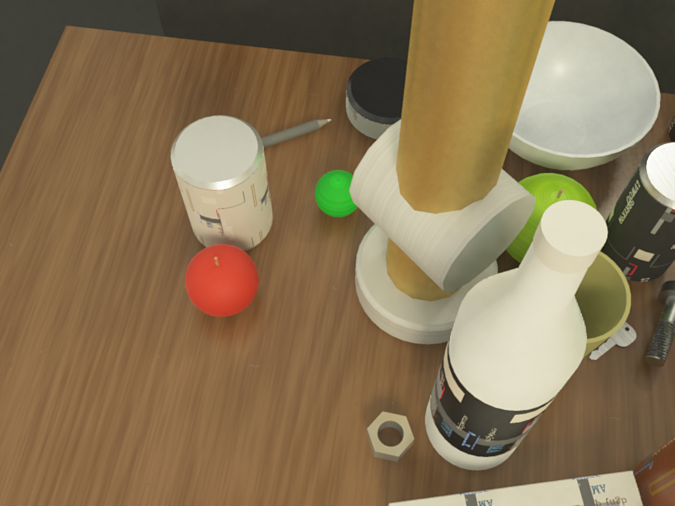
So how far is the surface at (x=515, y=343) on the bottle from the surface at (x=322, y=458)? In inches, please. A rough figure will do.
10 inches
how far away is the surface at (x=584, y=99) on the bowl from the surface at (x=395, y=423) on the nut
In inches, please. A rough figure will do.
15 inches
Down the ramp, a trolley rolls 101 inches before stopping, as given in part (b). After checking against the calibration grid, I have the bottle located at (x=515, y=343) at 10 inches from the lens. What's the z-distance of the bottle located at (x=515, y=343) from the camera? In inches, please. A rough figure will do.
10 inches
